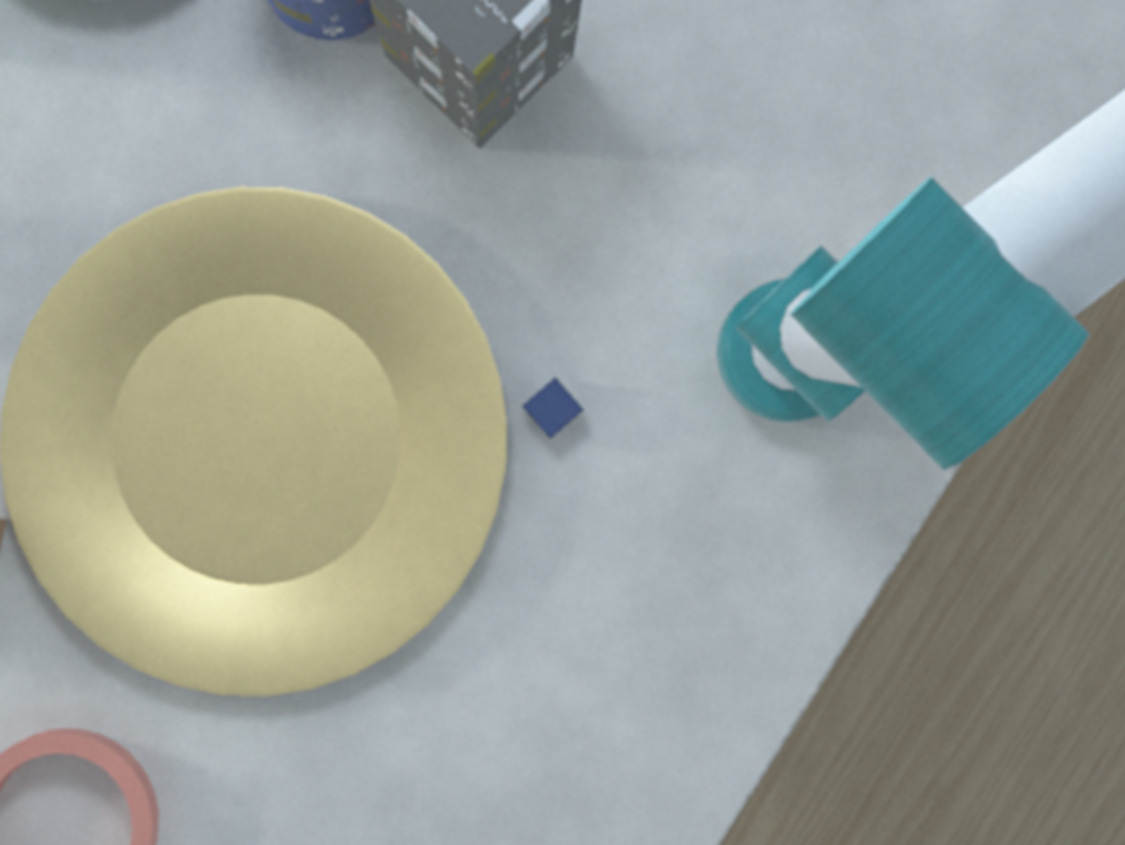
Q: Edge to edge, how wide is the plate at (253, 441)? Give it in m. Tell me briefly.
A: 0.263m wide.
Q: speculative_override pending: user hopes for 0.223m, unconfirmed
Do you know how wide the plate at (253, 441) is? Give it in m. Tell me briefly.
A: About 0.263m across.
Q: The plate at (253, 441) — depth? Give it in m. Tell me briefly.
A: About 1.188m.
